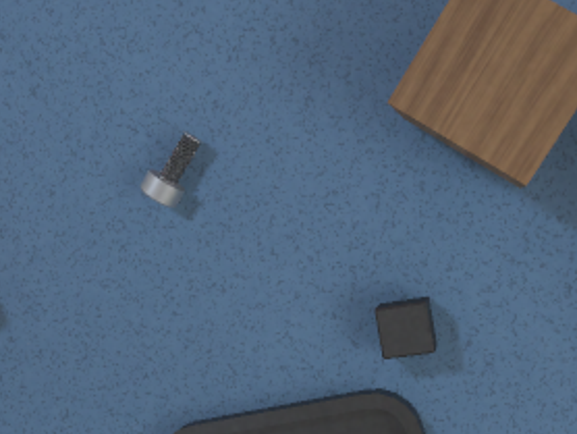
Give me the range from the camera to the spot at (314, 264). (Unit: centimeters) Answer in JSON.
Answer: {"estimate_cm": 38.3}
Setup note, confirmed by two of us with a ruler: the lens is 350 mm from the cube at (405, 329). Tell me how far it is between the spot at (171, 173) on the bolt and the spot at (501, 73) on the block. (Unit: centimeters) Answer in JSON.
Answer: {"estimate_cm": 15.4}
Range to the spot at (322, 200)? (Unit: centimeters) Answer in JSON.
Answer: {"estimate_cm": 38}
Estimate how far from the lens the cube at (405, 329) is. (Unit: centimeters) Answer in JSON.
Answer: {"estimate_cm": 35}
